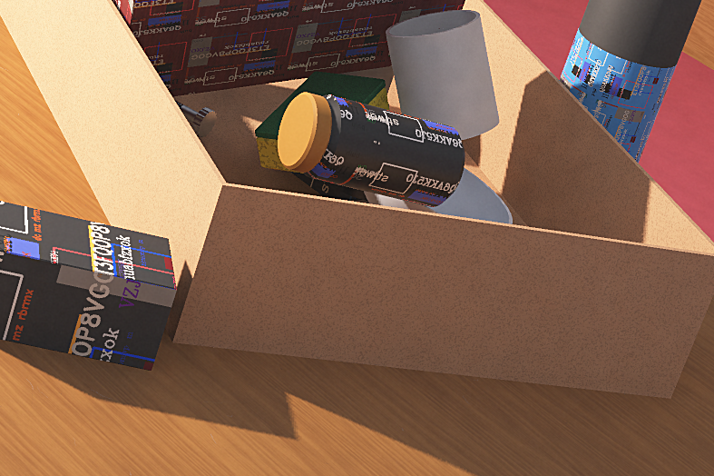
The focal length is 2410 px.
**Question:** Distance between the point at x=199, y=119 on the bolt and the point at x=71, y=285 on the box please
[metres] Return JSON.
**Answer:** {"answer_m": 0.43}

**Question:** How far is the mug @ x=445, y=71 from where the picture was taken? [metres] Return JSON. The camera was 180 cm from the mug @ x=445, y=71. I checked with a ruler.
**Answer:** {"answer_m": 1.8}

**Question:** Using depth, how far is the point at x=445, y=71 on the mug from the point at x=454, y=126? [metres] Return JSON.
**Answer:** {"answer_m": 0.04}

